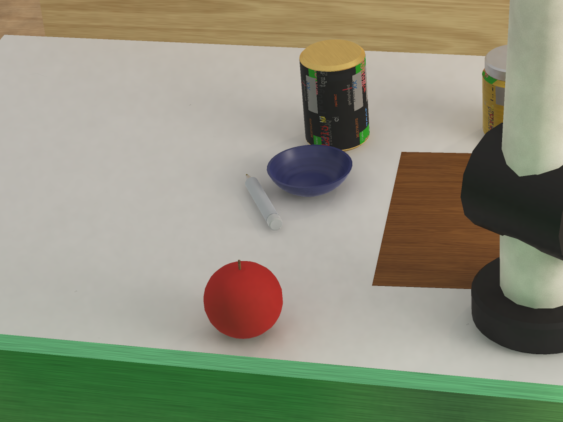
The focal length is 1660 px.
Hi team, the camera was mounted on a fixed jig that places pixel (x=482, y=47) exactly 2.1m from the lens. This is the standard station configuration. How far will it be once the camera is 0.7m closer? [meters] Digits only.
1.4
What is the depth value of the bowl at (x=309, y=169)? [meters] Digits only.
1.74
